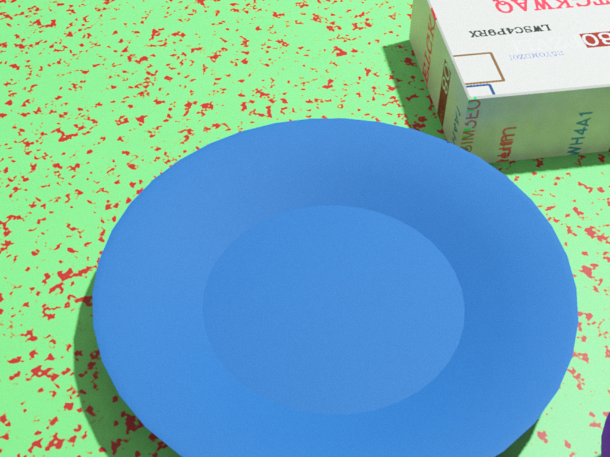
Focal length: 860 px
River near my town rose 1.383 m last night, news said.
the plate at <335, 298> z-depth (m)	0.326
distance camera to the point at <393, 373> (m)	0.304
